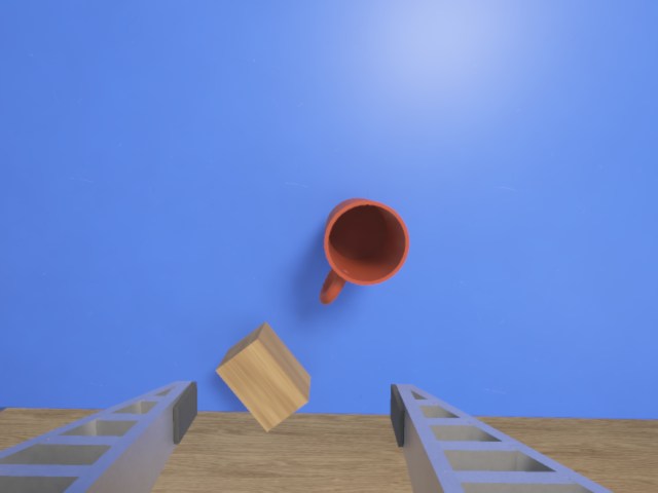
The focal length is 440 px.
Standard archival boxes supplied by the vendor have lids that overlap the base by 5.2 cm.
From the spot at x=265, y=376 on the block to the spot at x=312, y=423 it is 116.2 cm.
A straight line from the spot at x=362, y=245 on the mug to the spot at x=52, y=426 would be 152.3 cm long.
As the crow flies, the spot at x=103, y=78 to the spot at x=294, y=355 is 34.1 cm.
